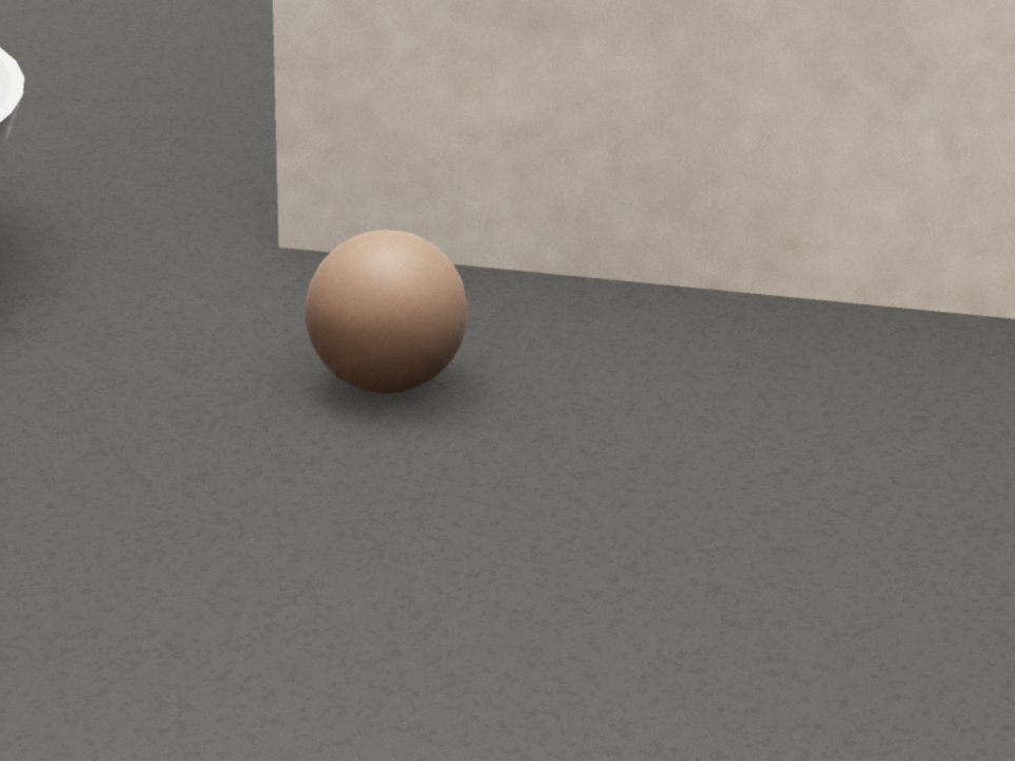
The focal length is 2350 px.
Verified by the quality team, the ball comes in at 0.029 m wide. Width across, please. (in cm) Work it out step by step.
Physical size ≈ 2.9 cm (as stated)
So the width is 2.9 cm.
